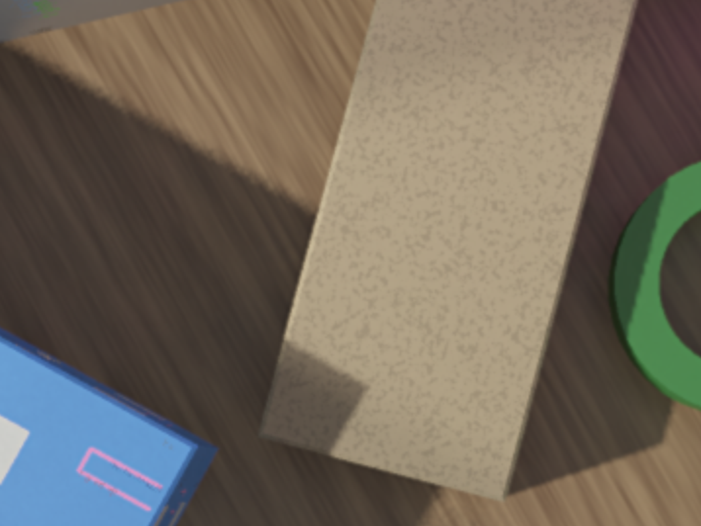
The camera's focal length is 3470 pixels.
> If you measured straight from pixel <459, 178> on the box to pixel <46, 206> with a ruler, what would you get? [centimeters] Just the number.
8.7
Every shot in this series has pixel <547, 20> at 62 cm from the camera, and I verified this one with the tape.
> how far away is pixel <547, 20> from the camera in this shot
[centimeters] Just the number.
62
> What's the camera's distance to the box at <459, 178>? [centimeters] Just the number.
61.8
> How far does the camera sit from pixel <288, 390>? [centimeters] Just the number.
61.6
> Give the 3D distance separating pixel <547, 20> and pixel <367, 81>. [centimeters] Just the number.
3.4
